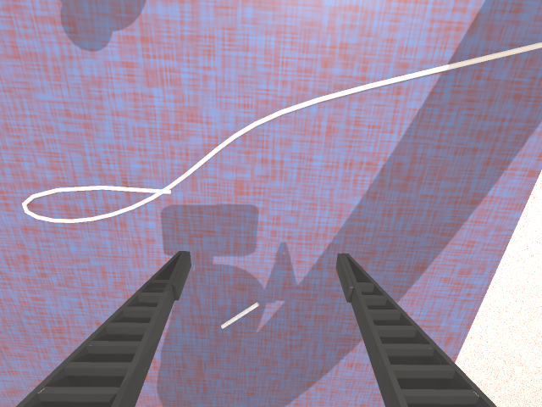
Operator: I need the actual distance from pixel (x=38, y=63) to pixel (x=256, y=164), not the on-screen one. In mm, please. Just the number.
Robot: 161
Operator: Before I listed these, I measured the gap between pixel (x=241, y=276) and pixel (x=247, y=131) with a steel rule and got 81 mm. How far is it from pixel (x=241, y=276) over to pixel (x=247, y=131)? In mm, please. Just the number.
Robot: 81
